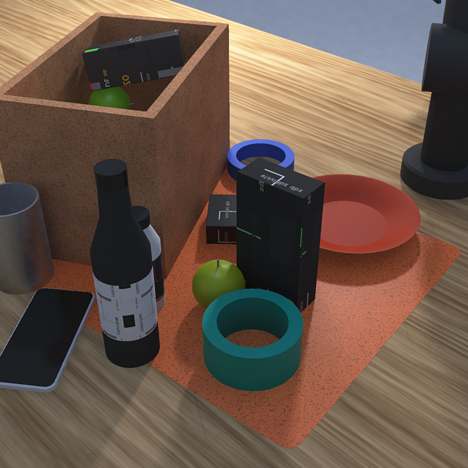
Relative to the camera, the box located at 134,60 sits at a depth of 90.4 centimetres.
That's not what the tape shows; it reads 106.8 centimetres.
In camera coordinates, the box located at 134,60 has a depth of 106.8 centimetres.
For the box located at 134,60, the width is 6.7 centimetres.
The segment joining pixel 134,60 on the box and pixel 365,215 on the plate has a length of 44.4 centimetres.
